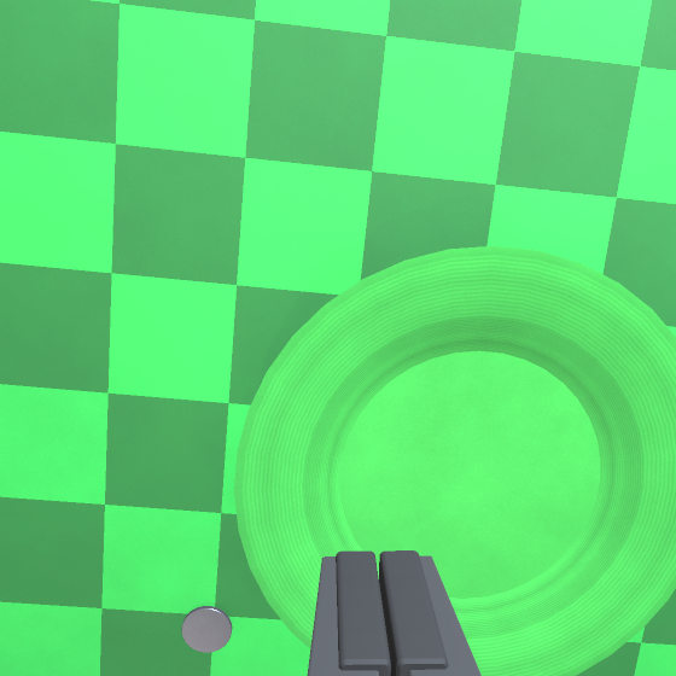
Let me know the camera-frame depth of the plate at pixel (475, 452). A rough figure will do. about 0.23 m
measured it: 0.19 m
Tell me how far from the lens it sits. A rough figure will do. 0.19 m
